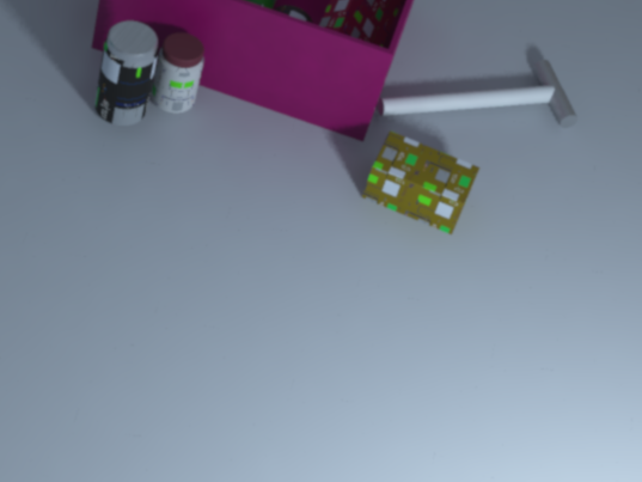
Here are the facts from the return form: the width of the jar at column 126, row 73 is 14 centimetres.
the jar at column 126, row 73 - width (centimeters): 14
